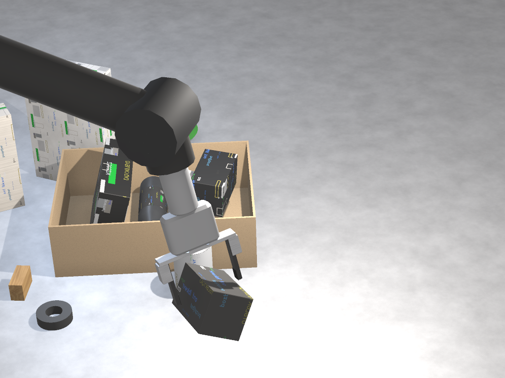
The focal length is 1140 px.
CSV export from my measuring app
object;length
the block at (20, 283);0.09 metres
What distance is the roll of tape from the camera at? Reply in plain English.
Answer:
Along the camera's viewing axis, the roll of tape is 2.6 metres out.
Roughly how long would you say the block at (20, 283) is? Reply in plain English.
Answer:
Along its longest axis, the block at (20, 283) measures 0.09 metres.
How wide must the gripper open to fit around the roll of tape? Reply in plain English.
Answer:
Edge to edge, the roll of tape spans 0.08 metres.
